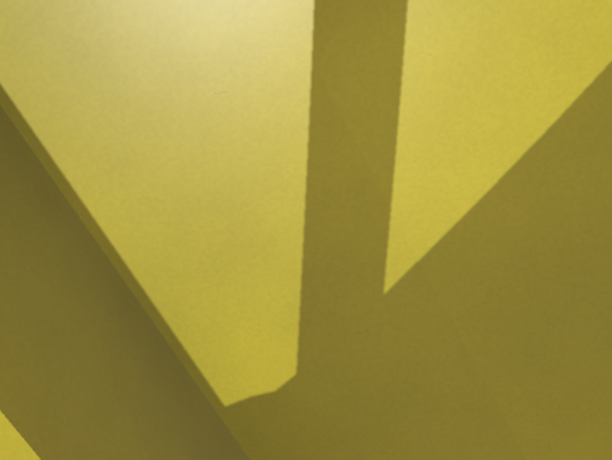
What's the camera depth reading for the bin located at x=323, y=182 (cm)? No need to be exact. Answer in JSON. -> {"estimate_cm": 13}
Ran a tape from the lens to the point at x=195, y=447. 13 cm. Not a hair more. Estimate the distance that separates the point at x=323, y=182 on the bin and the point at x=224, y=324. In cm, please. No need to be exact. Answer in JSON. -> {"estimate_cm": 3}
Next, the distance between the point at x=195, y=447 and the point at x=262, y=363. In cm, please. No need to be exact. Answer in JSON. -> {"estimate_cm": 2}
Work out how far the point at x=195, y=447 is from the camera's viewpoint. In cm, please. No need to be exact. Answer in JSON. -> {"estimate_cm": 13}
